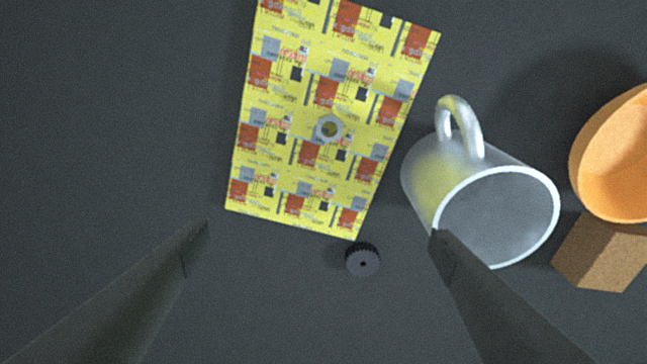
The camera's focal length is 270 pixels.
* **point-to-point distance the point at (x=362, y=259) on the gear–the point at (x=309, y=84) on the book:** 16.7 centimetres
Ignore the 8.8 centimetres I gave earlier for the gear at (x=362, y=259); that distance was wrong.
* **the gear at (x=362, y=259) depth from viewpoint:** 26.6 centimetres
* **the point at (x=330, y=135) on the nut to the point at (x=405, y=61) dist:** 7.5 centimetres
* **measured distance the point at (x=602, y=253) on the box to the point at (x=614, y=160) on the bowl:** 7.9 centimetres
